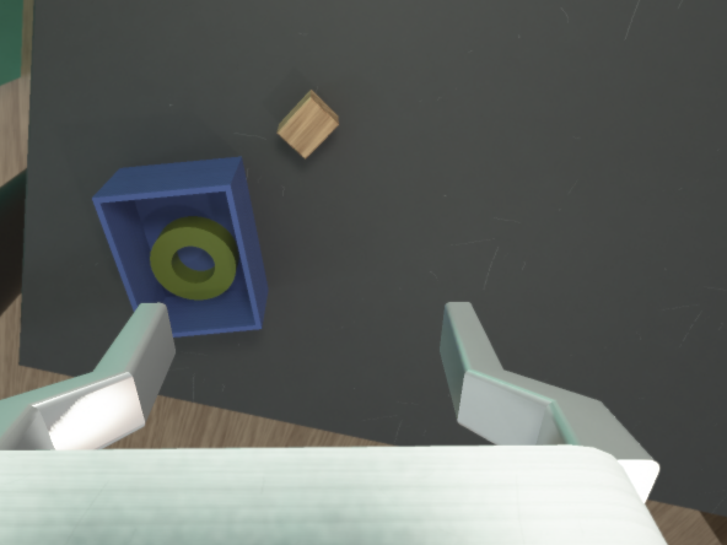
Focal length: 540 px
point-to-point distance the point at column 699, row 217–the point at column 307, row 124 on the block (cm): 31.7
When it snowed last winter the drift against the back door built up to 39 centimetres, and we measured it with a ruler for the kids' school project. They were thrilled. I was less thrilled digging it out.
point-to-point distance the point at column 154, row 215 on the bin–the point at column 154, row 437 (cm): 134.9
